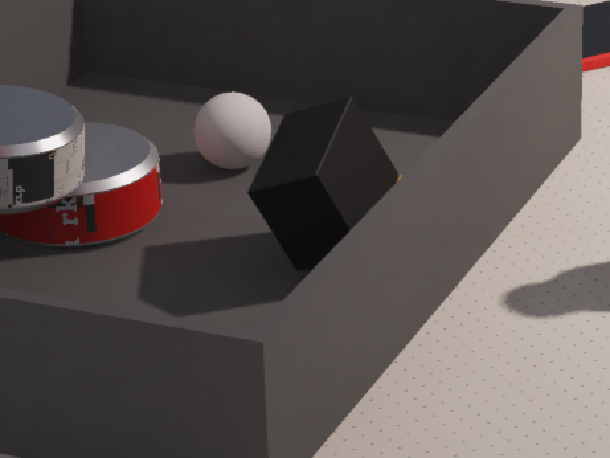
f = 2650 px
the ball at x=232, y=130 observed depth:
1349 mm
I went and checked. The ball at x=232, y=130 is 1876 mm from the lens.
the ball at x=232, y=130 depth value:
1876 mm
